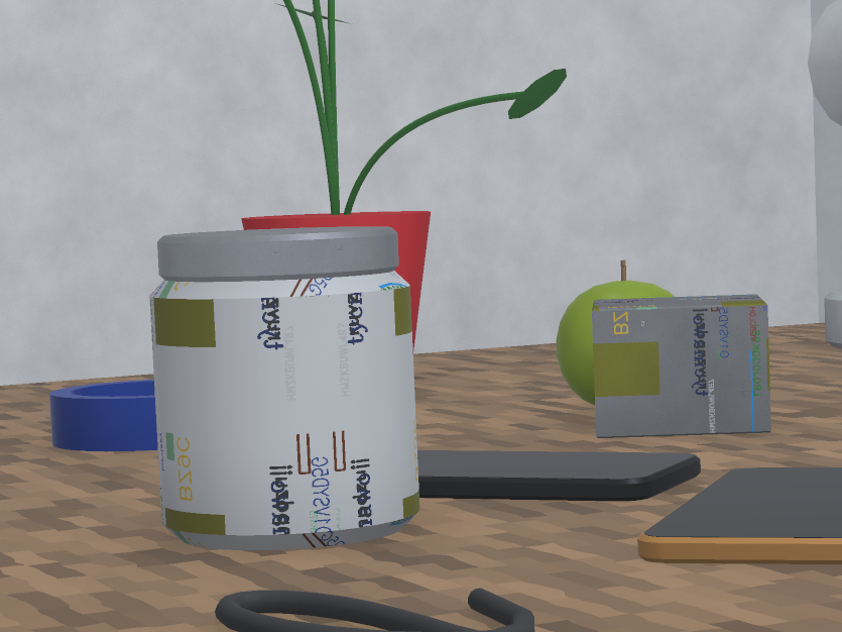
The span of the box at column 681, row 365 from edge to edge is 0.078 m.
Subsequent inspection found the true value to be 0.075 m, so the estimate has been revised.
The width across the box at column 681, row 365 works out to 0.075 m.
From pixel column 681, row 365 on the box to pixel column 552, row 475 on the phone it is 0.18 m.
